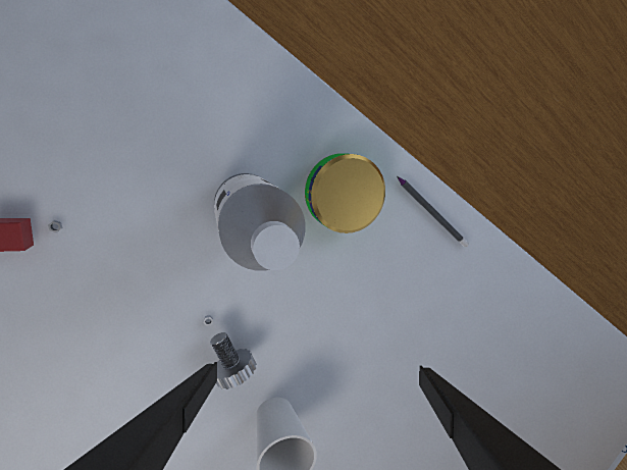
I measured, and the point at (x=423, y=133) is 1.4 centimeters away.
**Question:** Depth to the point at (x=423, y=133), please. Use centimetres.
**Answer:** Roughly 134.2 centimeters. The 1.4 centimeters figure must have the wrong number or unit.

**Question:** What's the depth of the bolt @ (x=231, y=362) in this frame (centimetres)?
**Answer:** About 40.6 centimeters

